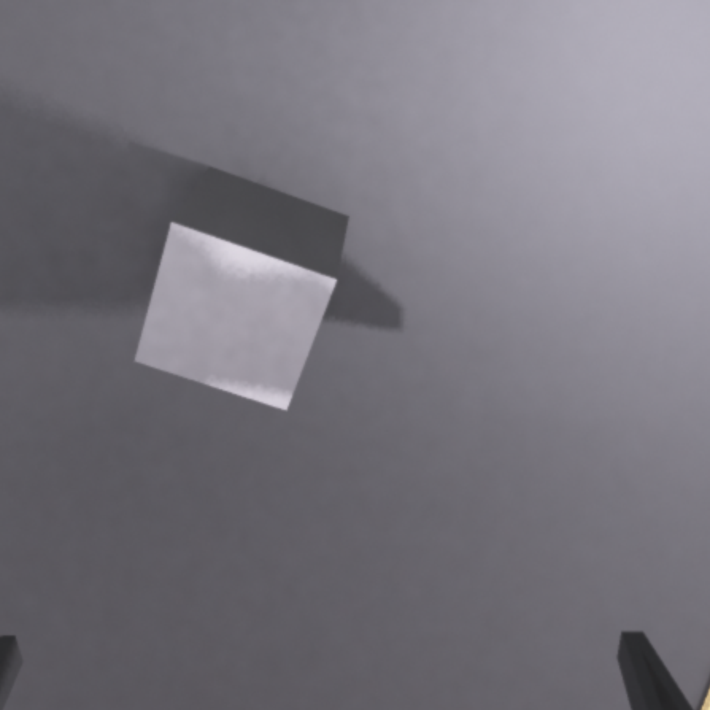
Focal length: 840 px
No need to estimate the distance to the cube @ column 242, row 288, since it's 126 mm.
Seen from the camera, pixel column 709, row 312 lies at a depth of 151 mm.
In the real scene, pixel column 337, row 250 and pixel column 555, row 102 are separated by 42 mm, point to point.
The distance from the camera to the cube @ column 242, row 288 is 126 mm.
